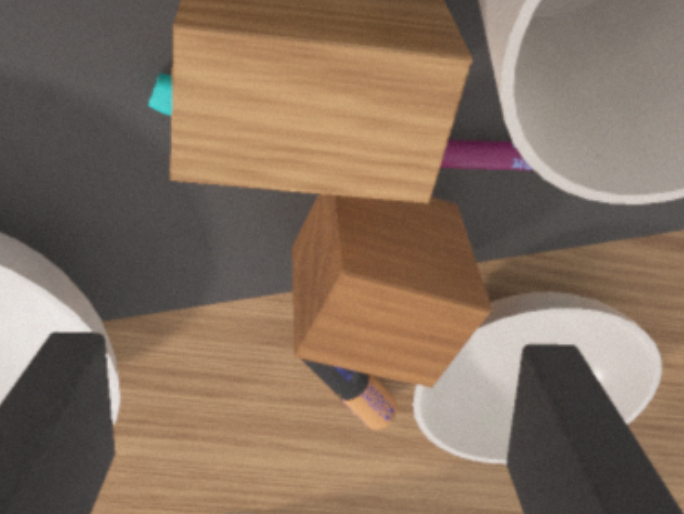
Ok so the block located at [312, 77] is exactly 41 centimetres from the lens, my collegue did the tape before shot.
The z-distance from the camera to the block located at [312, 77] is 41 centimetres.
